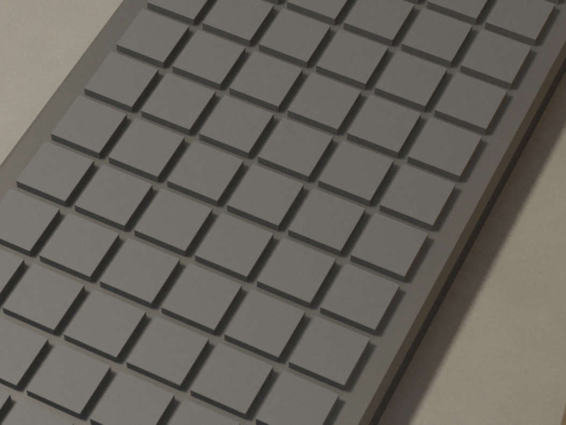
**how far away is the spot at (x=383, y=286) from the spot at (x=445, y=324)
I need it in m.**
0.025 m or so.

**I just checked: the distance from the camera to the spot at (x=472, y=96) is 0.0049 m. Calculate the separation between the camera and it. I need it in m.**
About 0.524 m, going by the photo. Is 0.0049 m a typo?

